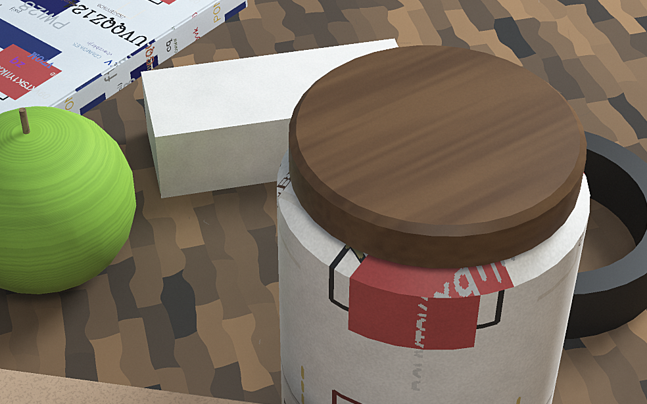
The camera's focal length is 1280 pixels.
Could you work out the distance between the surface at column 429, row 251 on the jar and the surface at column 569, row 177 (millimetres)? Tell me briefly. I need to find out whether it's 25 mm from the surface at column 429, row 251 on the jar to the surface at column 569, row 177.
roughly 42 mm
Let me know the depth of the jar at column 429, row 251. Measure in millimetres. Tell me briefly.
About 314 mm from the camera.
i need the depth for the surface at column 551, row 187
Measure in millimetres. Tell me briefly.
Maybe 321 mm.
